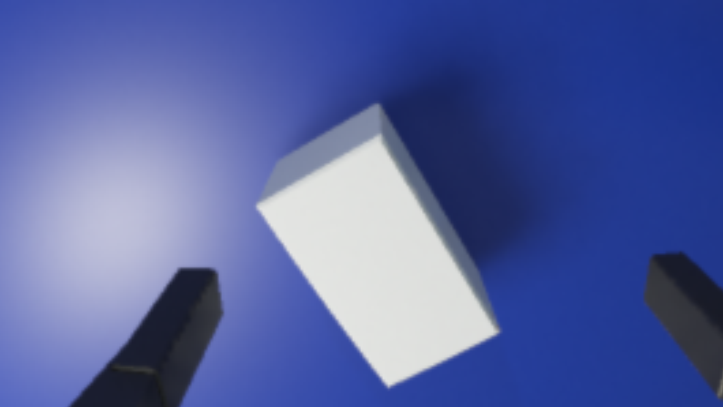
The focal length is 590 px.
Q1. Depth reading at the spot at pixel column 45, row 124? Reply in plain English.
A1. Its depth is about 0.235 metres.

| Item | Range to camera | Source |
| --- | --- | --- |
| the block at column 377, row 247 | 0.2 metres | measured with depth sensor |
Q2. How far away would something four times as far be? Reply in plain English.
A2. It works out to 0.8 metres.

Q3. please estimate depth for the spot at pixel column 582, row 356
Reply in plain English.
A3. 0.28 metres.

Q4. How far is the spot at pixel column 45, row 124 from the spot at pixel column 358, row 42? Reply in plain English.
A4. Straight line: 0.145 metres.

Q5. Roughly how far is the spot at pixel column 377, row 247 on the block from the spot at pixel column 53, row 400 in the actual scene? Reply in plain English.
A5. It comes to 0.228 metres.

